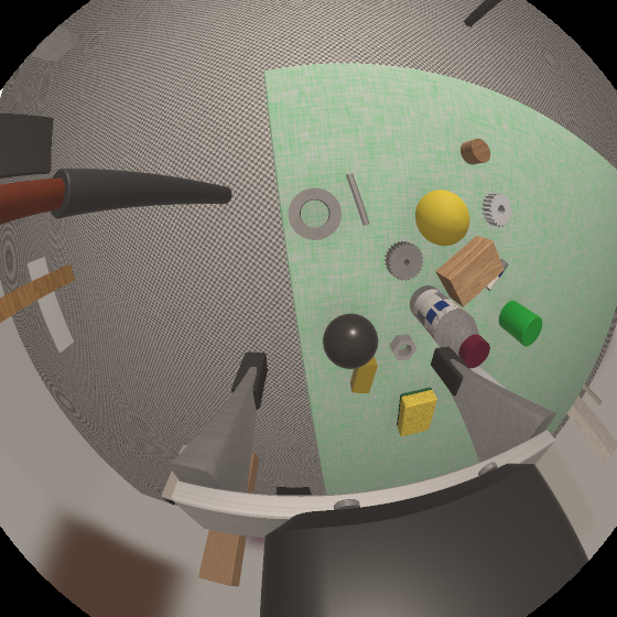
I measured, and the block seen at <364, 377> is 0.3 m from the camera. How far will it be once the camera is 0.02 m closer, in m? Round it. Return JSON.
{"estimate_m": 0.28}
